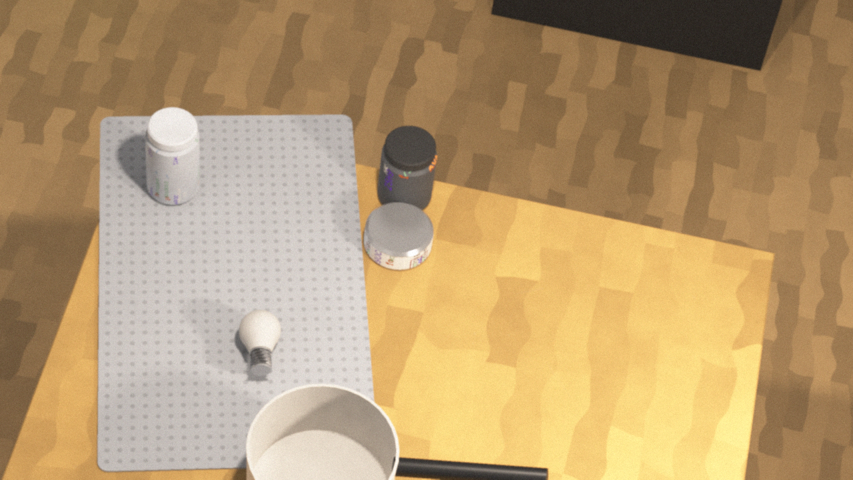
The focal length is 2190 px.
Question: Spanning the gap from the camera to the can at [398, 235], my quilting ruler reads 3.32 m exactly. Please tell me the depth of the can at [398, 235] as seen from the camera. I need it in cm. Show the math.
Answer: Distance = 332.0 cm, as given
So the depth is 332.0 cm.
